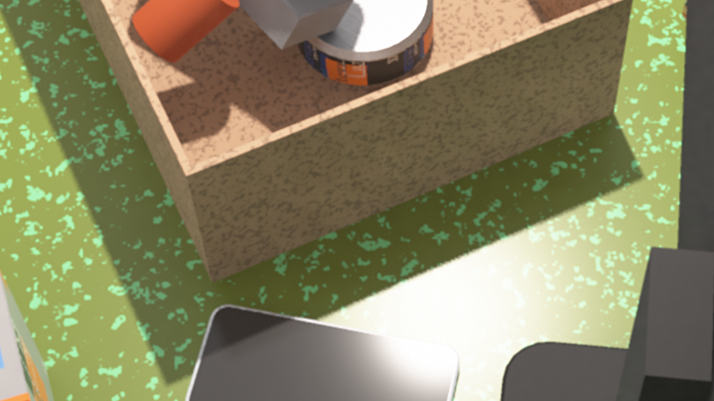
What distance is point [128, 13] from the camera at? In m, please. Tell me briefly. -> 1.08 meters from the camera.
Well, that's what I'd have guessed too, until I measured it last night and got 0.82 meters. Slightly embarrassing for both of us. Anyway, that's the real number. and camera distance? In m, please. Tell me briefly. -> 0.82 meters, as you mentioned.
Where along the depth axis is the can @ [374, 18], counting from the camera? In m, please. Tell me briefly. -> Depth: 0.78 meters.
